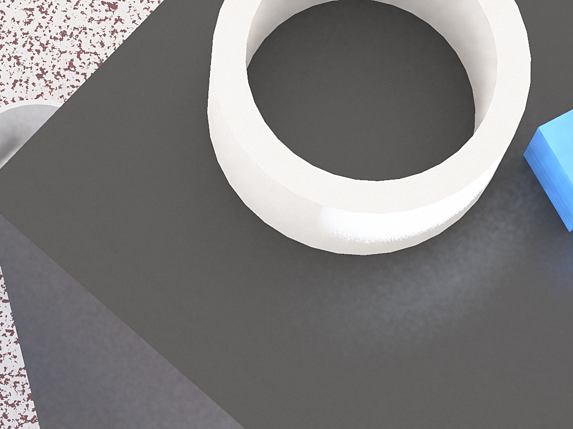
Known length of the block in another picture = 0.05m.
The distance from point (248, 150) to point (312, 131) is 0.06m.
